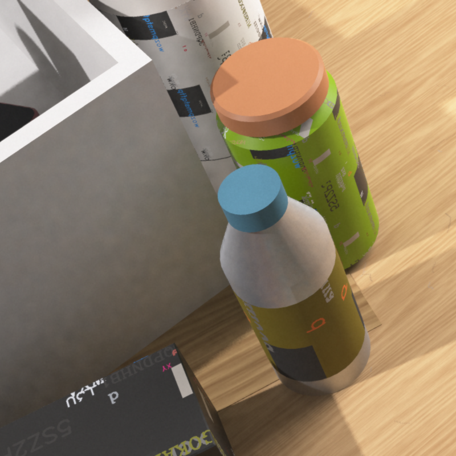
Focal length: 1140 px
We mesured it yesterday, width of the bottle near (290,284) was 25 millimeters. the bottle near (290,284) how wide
25 millimeters

